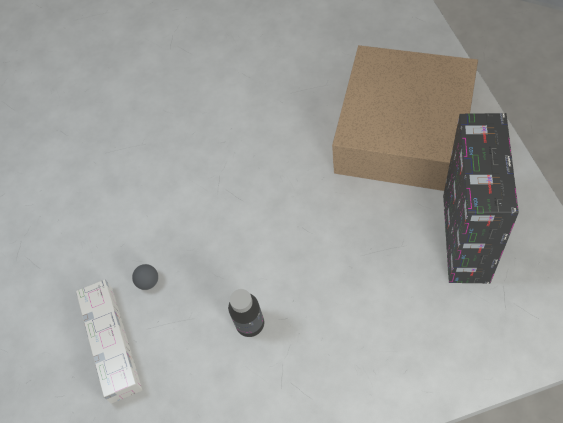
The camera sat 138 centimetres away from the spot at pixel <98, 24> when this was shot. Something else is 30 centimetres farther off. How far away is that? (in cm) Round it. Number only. 168
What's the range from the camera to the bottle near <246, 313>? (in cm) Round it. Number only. 96
